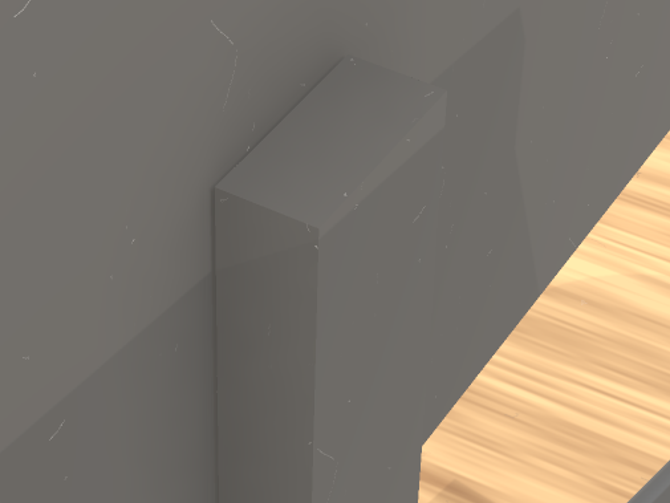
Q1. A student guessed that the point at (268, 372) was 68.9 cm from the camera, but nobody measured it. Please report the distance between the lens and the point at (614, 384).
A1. 83.1 cm.

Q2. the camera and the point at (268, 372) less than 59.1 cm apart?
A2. Yes.

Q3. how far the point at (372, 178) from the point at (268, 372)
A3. 5.1 cm.

